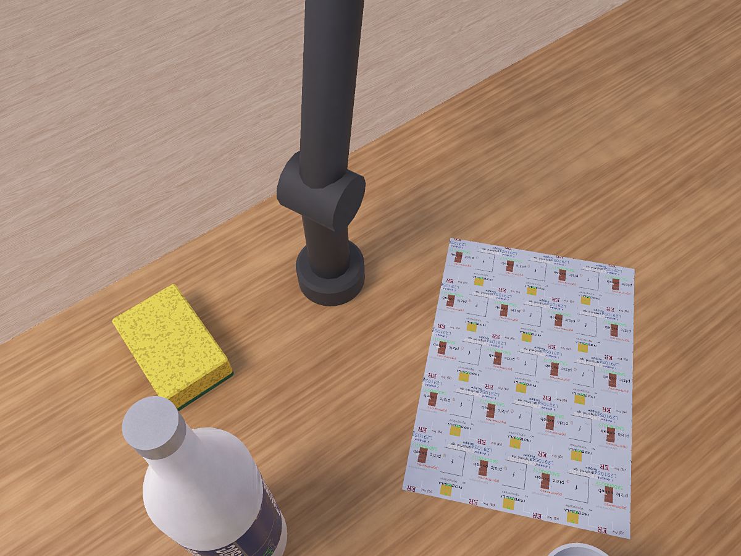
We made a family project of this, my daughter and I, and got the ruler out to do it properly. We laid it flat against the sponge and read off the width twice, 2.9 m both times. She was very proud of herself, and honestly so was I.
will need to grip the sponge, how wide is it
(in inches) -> 2.9 m can't be right. It looks like about 2.9in.
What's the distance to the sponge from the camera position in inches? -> 26.7in
